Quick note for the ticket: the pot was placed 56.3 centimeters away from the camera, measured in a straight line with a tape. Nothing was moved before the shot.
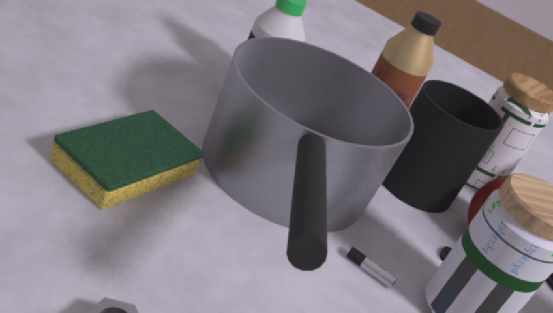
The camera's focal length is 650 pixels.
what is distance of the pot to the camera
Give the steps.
Distance from the camera ≈ 56.3 cm (from the question)
Answer: 56.3 cm
